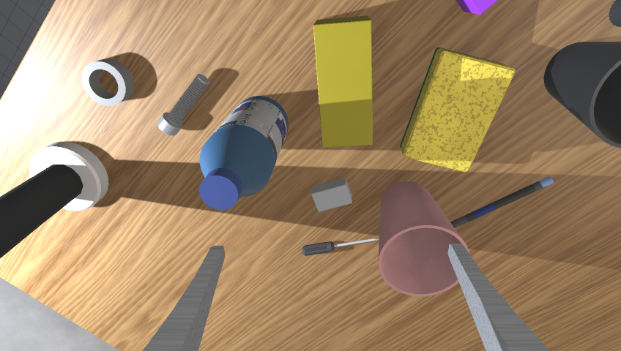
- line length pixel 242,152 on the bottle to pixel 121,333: 482 millimetres
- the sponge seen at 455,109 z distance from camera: 384 millimetres
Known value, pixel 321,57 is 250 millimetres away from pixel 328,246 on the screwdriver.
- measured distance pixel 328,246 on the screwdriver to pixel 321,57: 250 millimetres
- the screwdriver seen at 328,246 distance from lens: 490 millimetres
